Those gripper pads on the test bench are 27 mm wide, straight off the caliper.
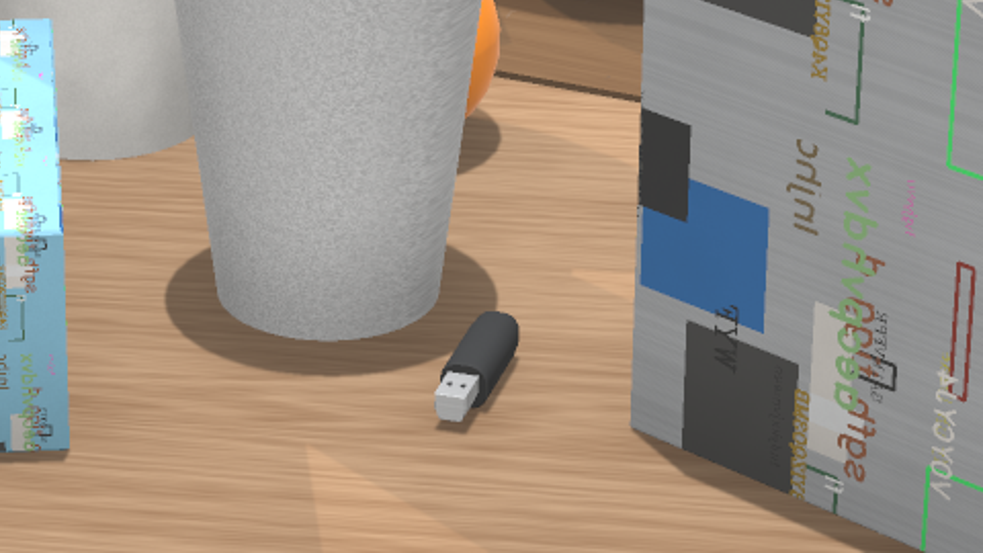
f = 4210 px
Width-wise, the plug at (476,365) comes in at 13 mm.
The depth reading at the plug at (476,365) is 1055 mm.
